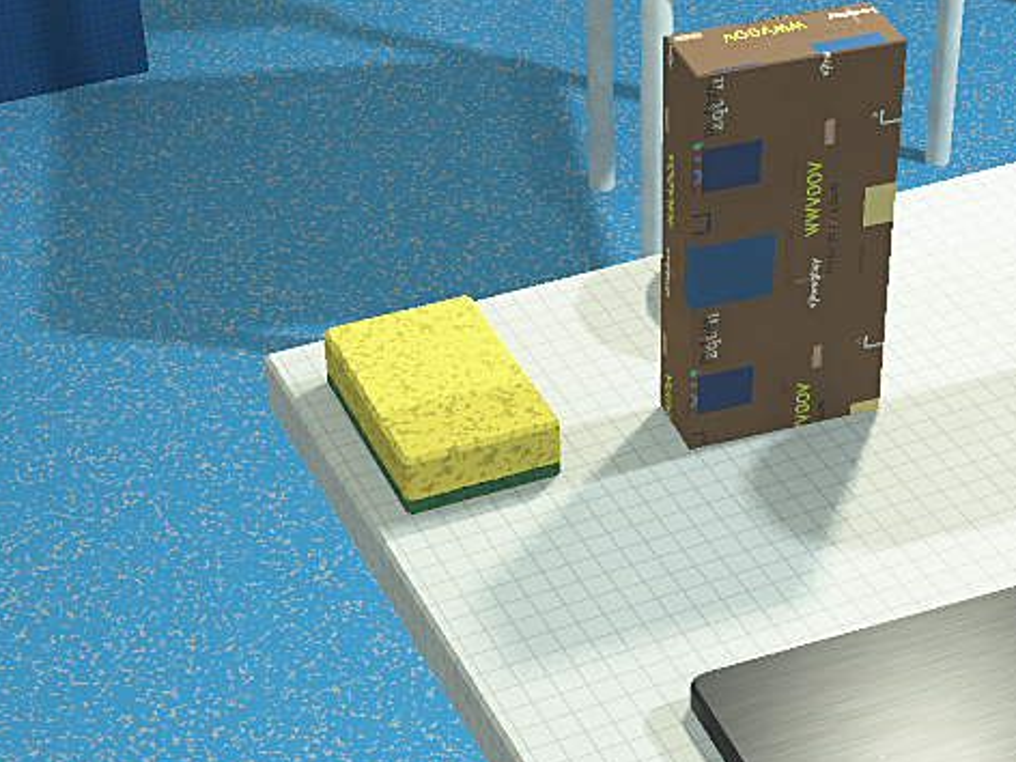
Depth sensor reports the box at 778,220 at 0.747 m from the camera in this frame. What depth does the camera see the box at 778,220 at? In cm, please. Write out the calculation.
Depth: about 74.7 cm, as given
So the depth is 74.7 cm.
